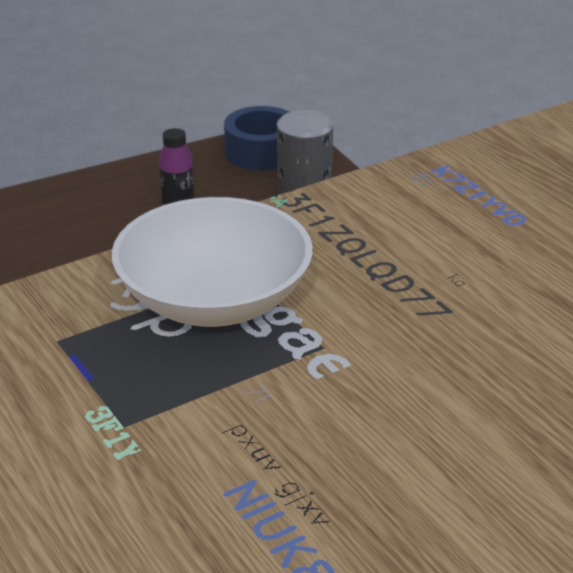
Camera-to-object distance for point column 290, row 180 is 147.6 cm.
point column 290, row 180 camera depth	147.6 cm
